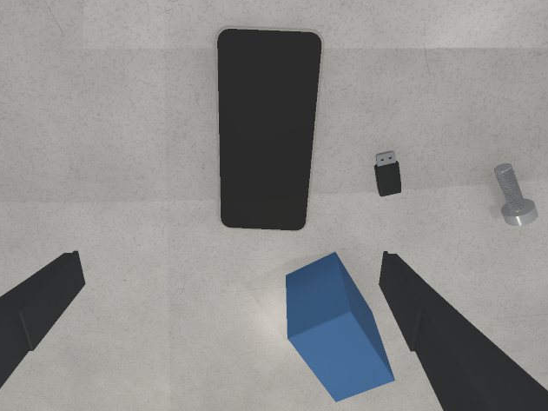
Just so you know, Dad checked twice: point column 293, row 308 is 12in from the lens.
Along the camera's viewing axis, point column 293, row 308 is 12in out.
